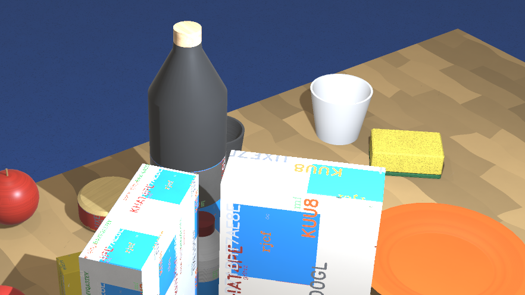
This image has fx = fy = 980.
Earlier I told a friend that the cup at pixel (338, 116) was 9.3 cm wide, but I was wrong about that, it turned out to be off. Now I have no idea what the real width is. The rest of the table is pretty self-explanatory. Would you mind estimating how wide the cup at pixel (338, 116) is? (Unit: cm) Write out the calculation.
Distance from the camera ≈ 139.8 cm
Edge pixels: (313, 109), (366, 109)
Size in the image = 366 - 313 = 53 px
True size = distance from the camera · size in the image / focal length = 139.8 · 53 / 980 = 7.6 cm
